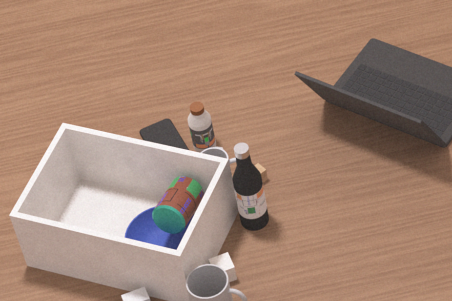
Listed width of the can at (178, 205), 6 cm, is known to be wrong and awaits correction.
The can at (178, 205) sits 372 cm from the camera.
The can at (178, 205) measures 7 cm across.
